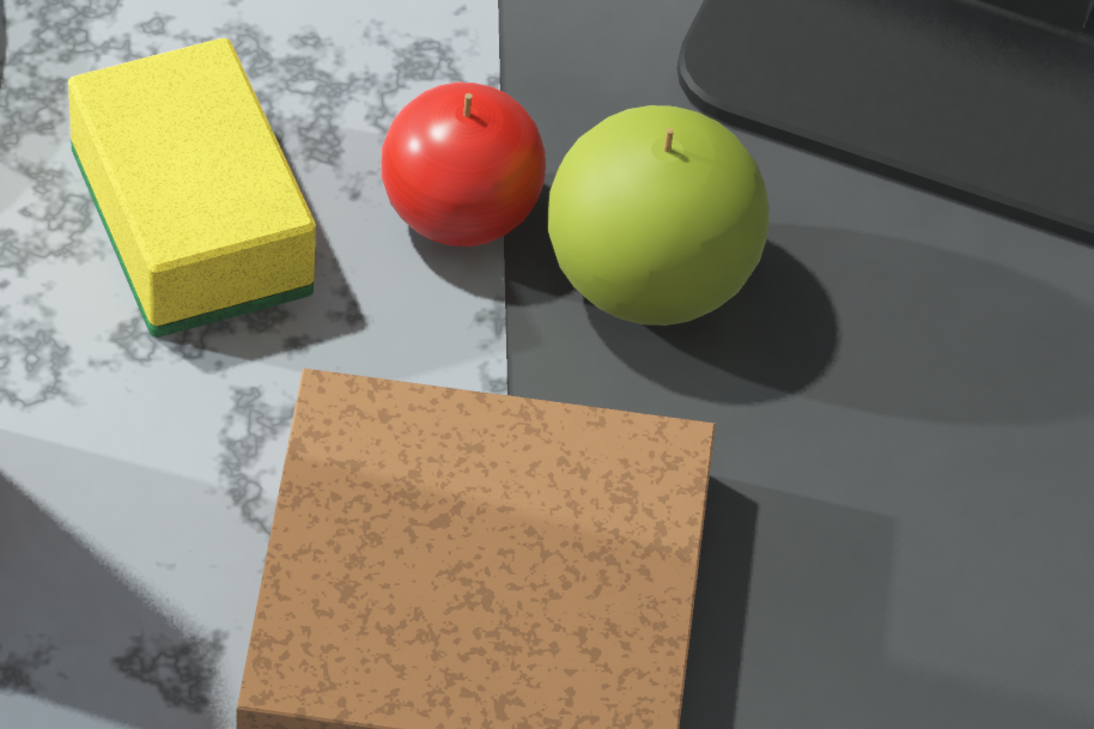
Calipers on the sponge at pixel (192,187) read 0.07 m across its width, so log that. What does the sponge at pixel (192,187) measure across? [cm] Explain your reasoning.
Physical size = 7.0 cm (given)
So the width is 7.0 cm.
